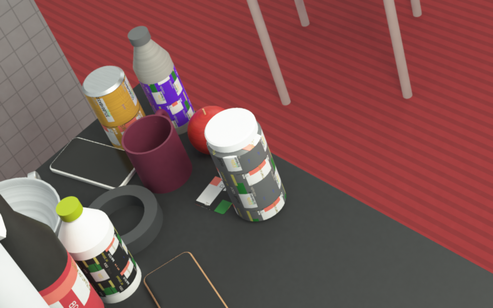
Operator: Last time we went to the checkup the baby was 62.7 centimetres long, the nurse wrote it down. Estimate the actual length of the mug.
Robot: 11.4 centimetres
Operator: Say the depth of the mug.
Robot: 121.1 centimetres
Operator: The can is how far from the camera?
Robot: 126.6 centimetres
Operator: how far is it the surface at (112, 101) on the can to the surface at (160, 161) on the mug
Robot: 12.7 centimetres
